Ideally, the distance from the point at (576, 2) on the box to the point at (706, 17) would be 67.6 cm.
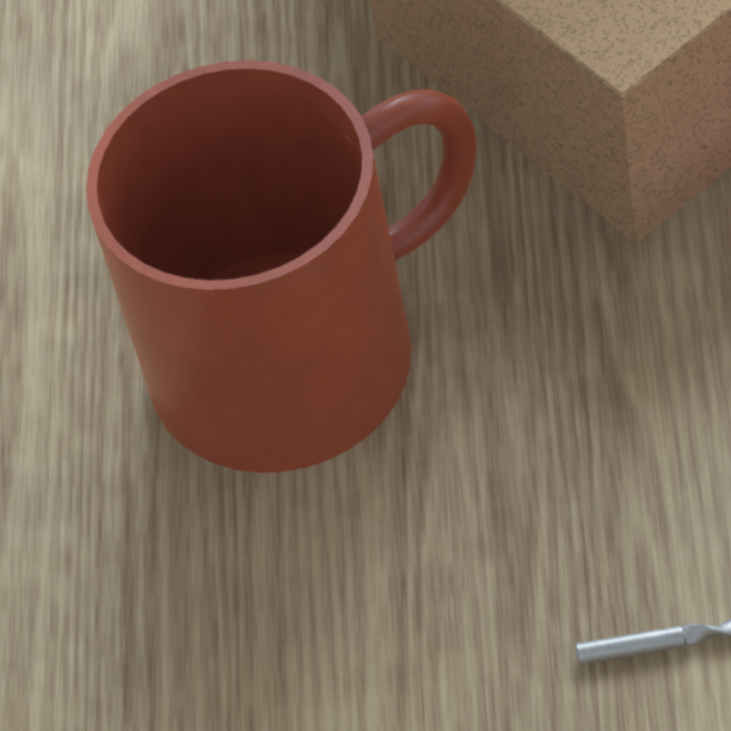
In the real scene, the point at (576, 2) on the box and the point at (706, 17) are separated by 3.9 cm, point to point.
